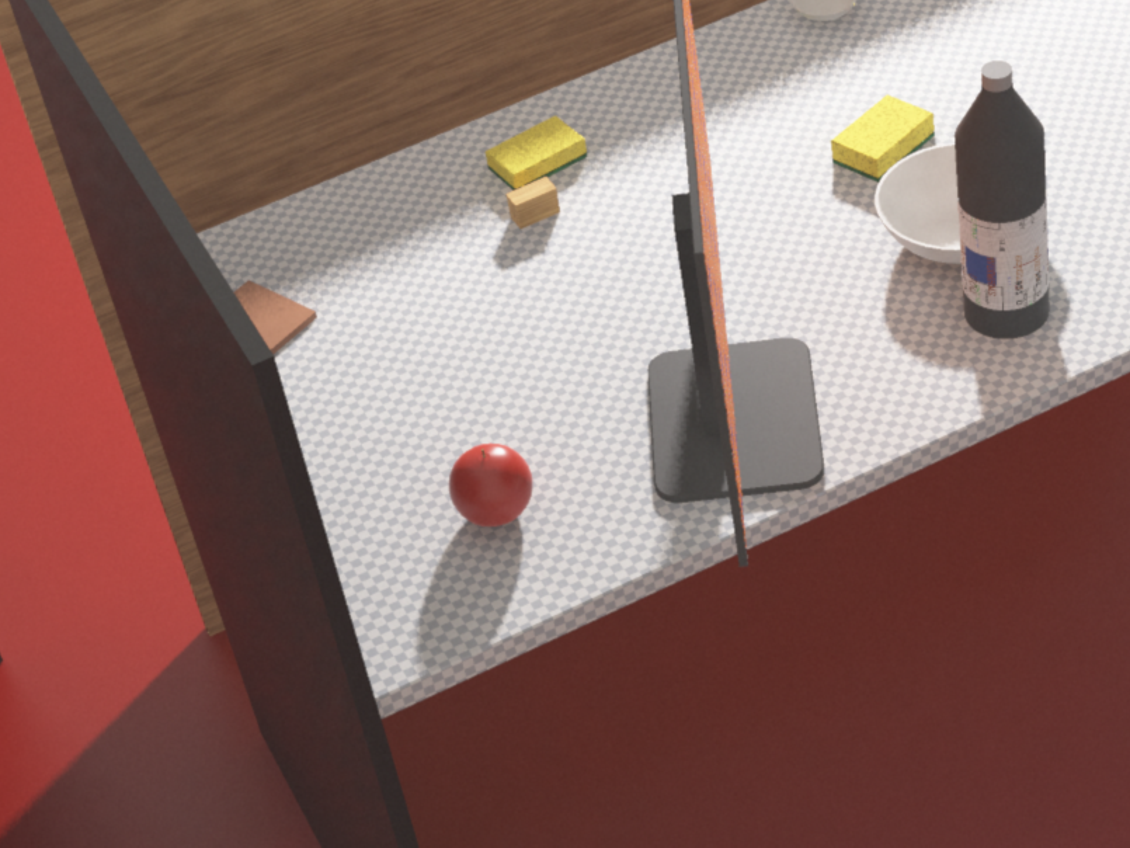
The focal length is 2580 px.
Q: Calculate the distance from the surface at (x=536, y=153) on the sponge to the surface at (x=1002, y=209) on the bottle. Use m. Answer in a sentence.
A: I get 0.63 meters.
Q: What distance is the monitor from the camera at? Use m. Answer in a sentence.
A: It's 2.67 meters away.
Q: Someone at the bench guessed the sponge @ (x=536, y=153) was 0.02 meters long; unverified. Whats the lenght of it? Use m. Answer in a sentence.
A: My estimate is 0.11 meters.
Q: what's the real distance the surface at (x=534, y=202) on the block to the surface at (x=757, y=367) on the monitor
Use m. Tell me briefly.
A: Approximately 0.38 meters.
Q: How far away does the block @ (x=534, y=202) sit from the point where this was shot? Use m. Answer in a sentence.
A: It's about 2.9 meters away.
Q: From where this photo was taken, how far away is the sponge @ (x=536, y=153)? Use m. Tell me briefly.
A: Depth: 2.97 meters.
